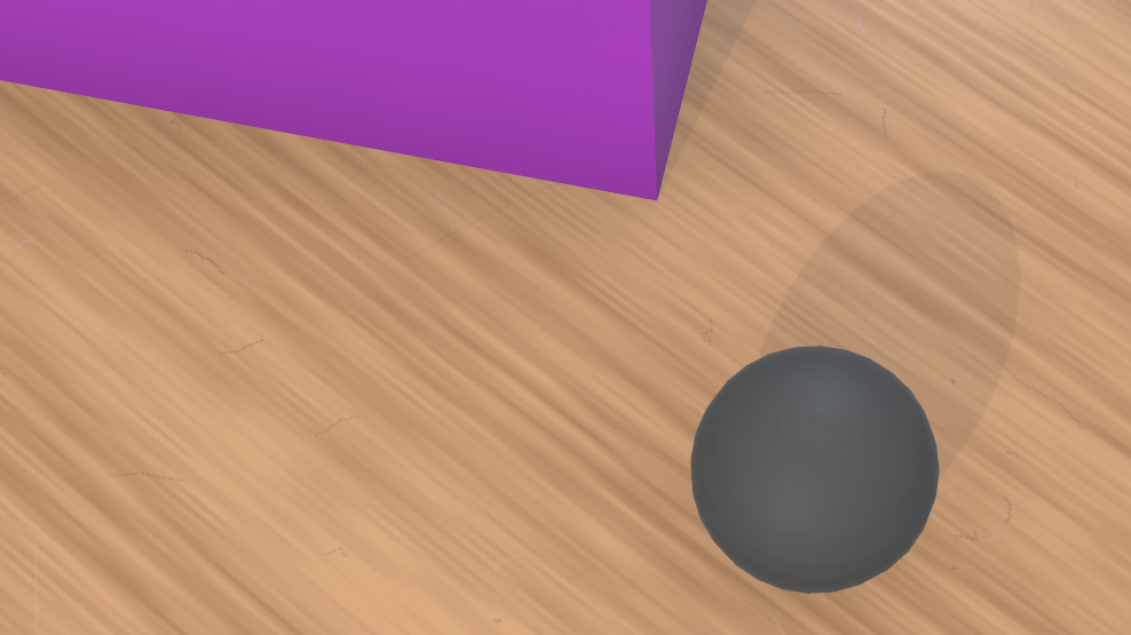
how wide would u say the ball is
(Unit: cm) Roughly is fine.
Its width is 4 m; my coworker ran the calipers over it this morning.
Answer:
That 4 m doesn't fit this picture. I'd estimate 4 cm.
